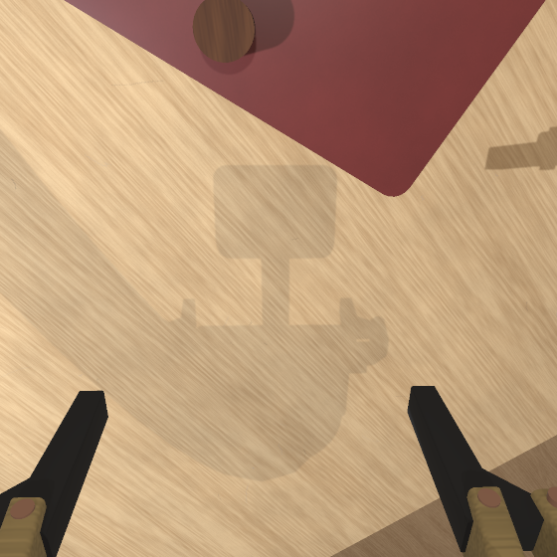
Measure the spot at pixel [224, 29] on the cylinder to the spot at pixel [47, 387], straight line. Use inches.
11.2 inches

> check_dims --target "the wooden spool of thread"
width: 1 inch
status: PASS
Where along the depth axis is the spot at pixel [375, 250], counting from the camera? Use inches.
Approximately 13.6 inches.

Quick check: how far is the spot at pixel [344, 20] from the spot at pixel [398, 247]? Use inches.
Roughly 5.6 inches.

